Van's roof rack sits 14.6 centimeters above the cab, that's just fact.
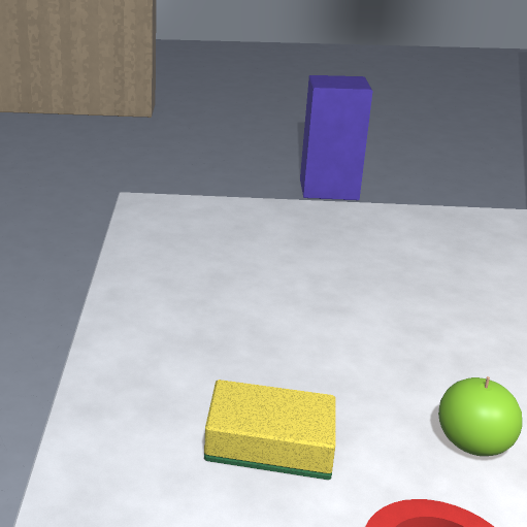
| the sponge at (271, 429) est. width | 7.2 centimeters |
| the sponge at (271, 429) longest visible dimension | 10.7 centimeters |
